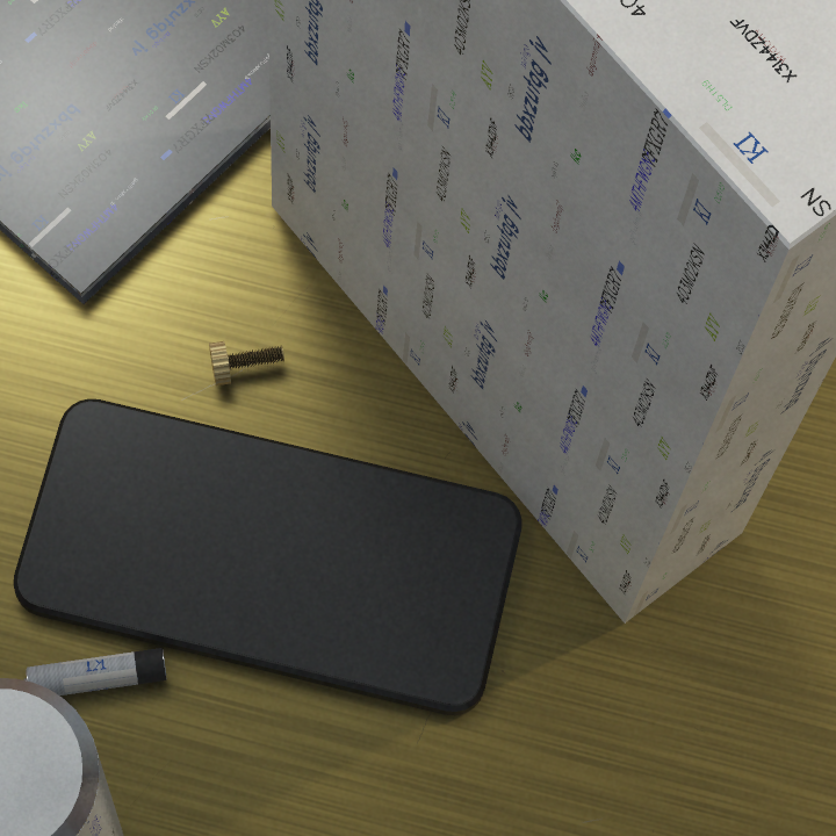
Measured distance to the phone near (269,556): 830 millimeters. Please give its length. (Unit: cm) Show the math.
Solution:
Distance = 83.0 cm (your figure)
Opposite edges: (37, 498), (502, 611)
Span in the image = sqrt((502 - 37)**2 + (611 - 498)**2) = 479 px
Focal length ~ 2560 px
Physical span = distance * span in the image / focal length = 83.0 * 479 / 2560 = 15.5 cm
